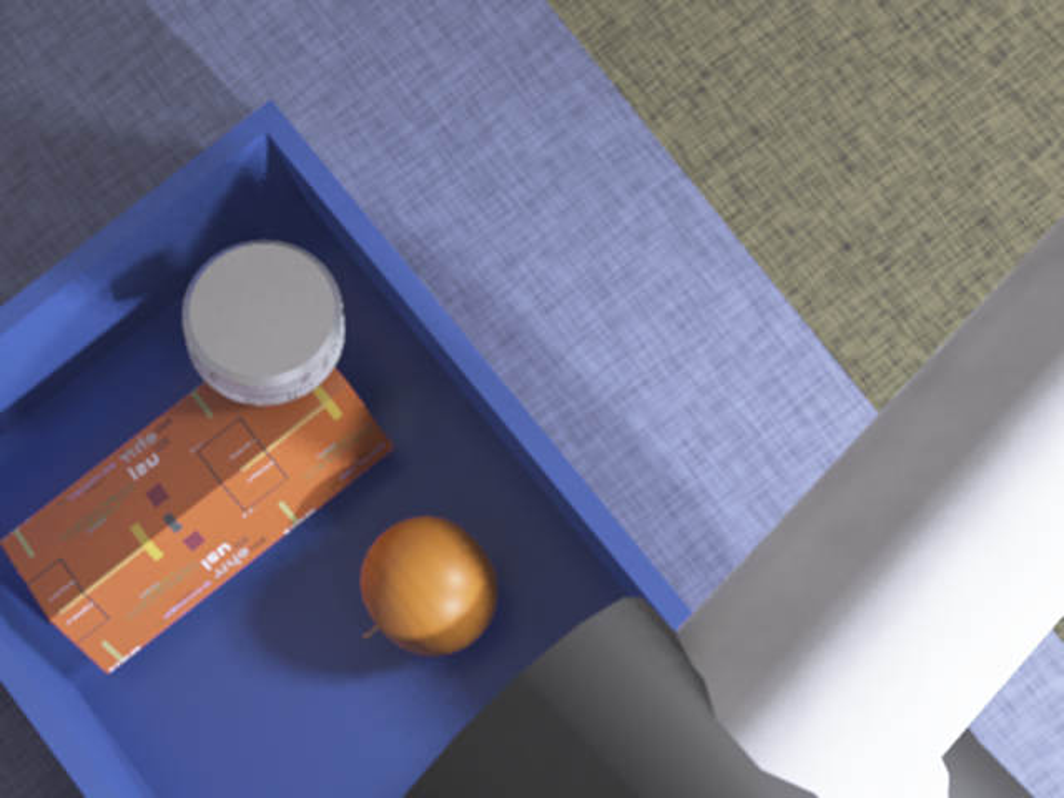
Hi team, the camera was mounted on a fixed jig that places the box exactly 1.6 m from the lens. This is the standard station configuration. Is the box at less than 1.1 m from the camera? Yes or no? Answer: no
